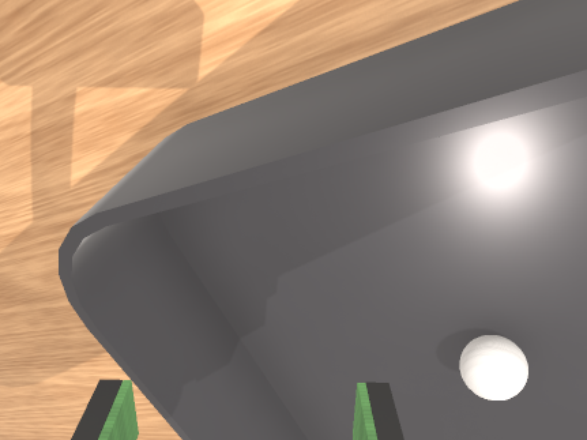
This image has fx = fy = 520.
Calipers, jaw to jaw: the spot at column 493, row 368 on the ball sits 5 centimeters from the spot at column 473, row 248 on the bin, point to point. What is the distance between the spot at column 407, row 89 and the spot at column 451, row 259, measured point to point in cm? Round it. approximately 10 centimeters
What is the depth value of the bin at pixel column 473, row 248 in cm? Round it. approximately 21 centimeters
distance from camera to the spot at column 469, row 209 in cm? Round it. approximately 20 centimeters
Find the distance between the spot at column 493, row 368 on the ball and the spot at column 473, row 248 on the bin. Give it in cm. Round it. 5 centimeters
